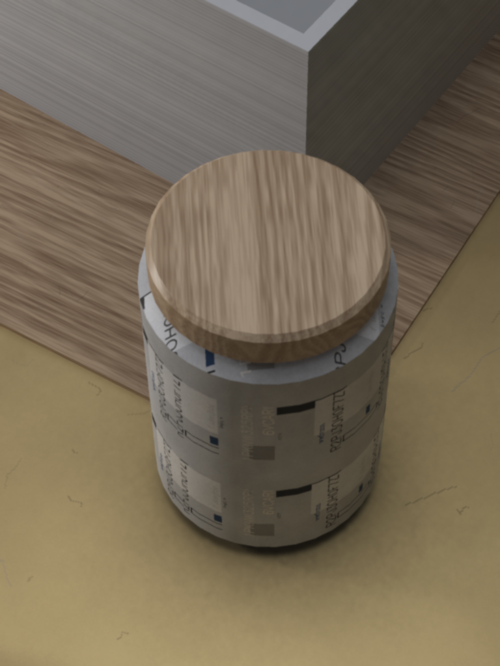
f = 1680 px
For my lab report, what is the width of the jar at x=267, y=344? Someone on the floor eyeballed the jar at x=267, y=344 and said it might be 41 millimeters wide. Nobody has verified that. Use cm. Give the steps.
Distance from the camera: about 56.8 cm
Edge pixels: (145, 361), (393, 335)
Size in the image = sqrt((393 - 145)^2 + (361 - 335)^2) = 249 px
Real size = distance from the camera * size in the image / focal length = 56.8 * 249 / 1680 = 8.4 cm
